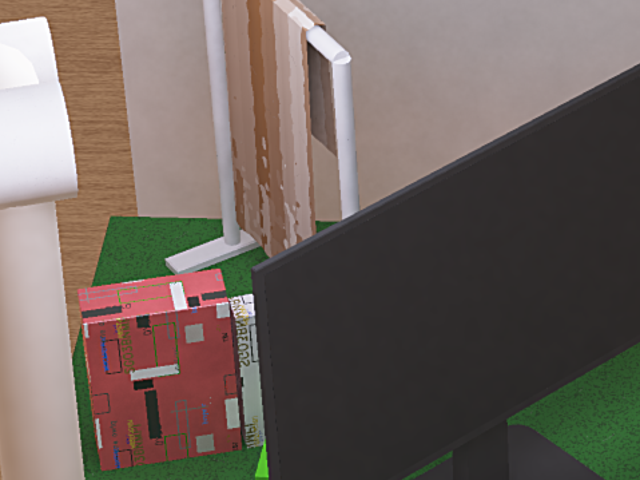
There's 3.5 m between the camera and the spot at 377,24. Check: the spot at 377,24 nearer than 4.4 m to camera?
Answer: yes
